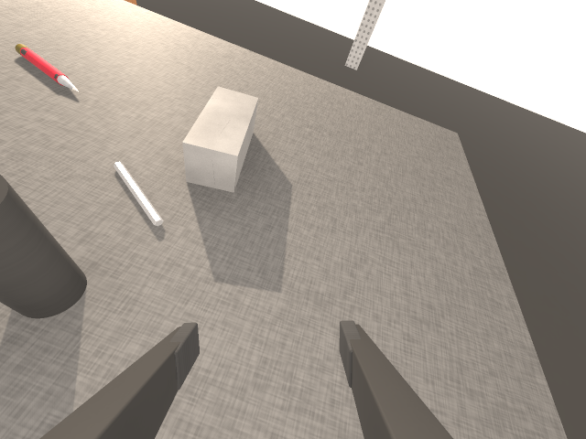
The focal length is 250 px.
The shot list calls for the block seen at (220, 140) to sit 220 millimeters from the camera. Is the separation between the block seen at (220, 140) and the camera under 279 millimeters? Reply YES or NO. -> YES.
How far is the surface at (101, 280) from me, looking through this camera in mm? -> 150
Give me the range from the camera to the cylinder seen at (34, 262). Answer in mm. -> 106
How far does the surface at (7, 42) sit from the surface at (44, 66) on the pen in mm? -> 82
